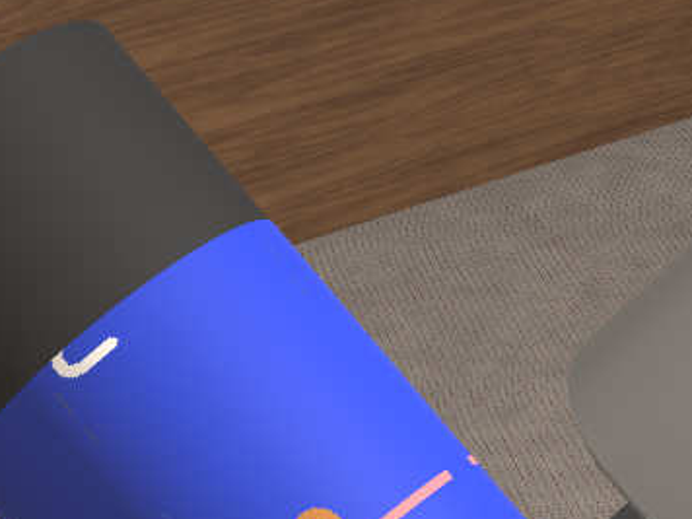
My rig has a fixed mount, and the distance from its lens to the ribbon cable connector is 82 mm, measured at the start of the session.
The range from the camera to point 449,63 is 3847 mm.
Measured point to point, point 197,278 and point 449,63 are 3499 mm apart.
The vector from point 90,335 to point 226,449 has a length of 25 mm.
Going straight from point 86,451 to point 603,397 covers 109 mm.
